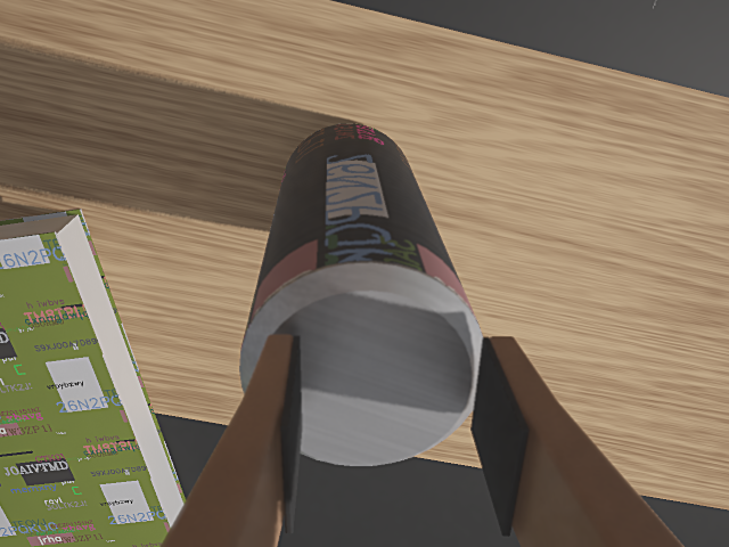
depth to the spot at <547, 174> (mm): 244
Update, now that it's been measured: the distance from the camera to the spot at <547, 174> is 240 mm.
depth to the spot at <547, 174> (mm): 240
